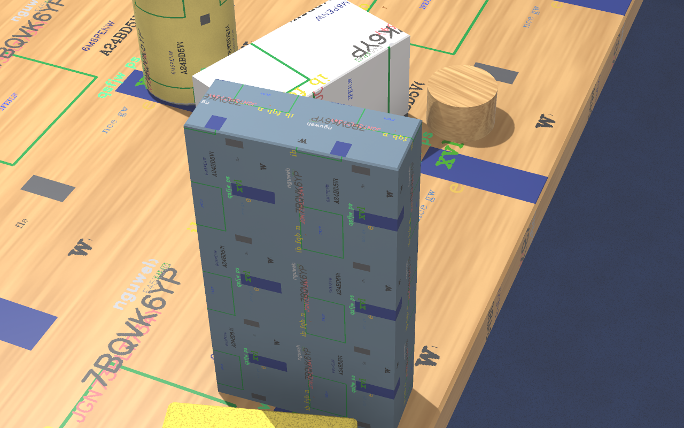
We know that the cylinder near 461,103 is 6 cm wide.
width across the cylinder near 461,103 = 6 cm
